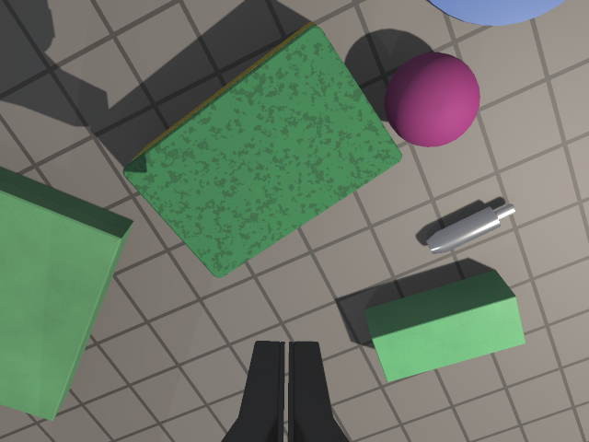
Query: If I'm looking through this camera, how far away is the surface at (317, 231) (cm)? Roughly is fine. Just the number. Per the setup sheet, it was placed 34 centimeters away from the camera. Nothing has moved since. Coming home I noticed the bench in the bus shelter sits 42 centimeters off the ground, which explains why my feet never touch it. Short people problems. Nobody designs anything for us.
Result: 34
